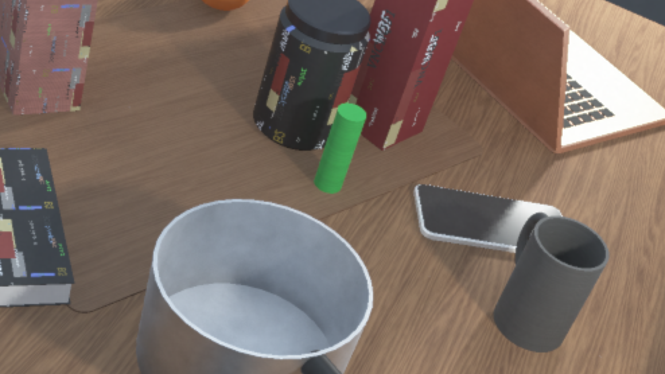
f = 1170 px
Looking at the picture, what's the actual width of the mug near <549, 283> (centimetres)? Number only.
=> 6.6
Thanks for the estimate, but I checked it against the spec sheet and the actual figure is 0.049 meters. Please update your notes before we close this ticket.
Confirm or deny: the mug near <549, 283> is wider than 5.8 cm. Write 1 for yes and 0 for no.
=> 0
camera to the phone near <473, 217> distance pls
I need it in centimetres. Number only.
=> 86.4
